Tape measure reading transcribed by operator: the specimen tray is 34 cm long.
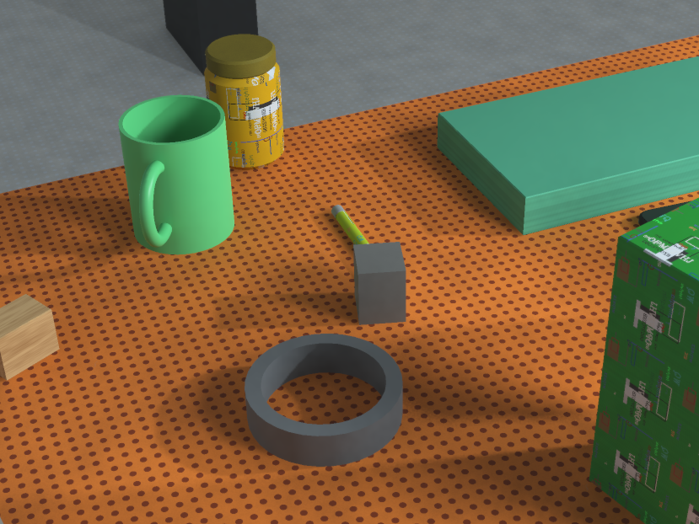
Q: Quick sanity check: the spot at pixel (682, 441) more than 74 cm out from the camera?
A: No.
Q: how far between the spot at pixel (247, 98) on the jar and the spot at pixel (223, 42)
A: About 5 cm.
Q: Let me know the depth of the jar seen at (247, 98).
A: About 96 cm.
